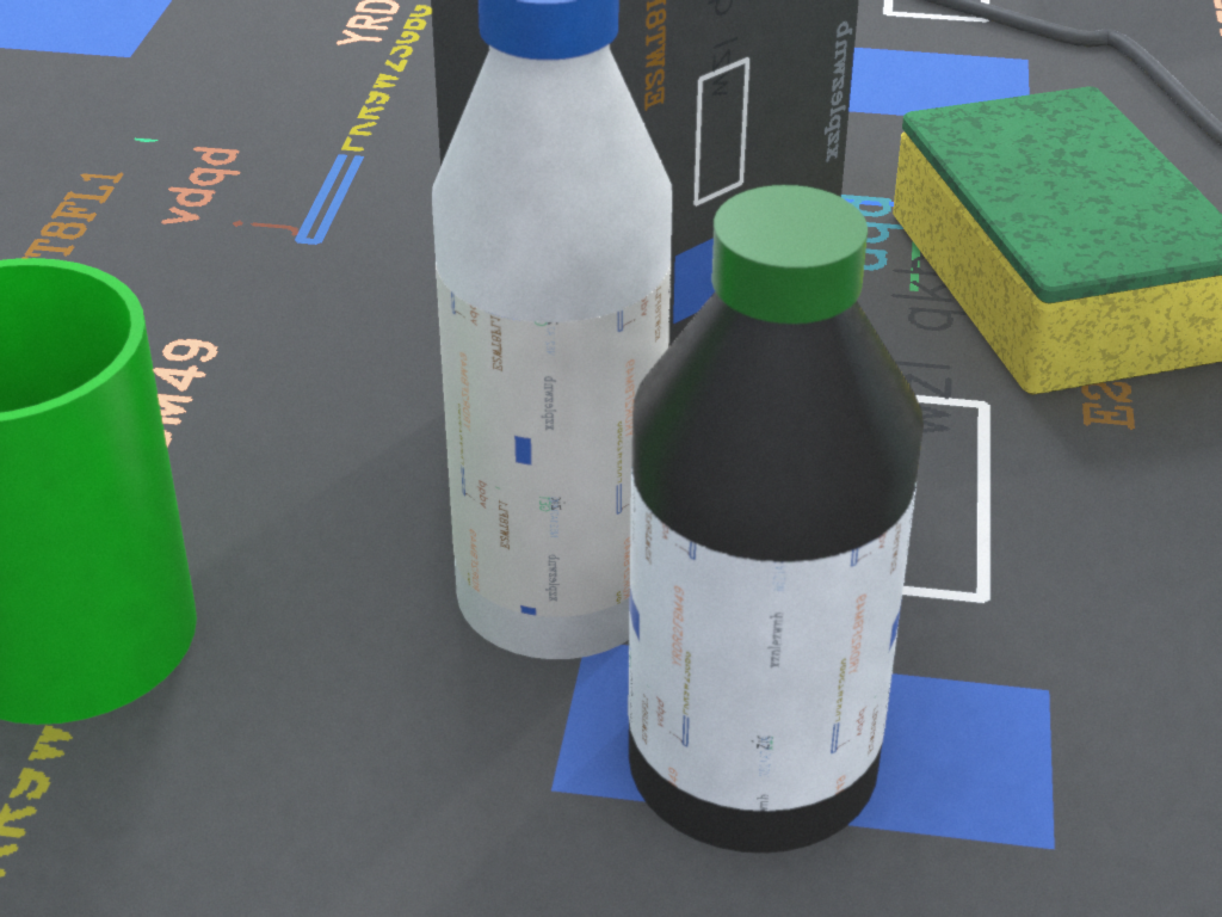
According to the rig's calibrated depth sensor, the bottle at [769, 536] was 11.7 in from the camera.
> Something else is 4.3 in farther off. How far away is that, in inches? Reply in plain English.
That would be 16 in.
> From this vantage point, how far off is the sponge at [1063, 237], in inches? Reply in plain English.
It's 17.5 in away.
